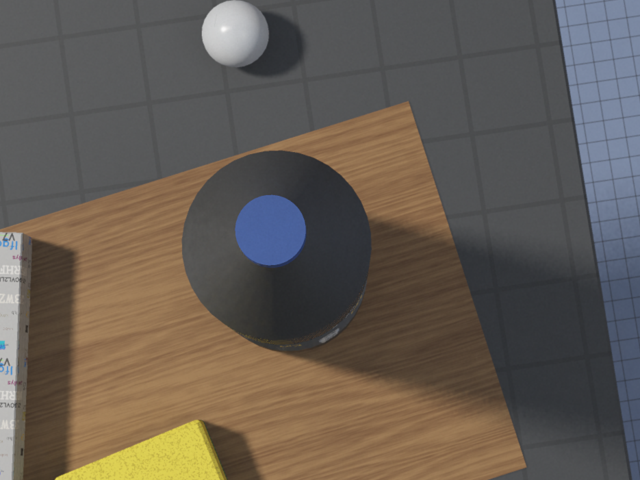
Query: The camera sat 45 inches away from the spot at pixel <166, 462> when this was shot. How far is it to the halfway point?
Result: 22.5 inches.
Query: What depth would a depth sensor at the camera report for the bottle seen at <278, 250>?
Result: 34.3 inches.
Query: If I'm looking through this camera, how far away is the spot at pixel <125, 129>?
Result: 46.9 inches.
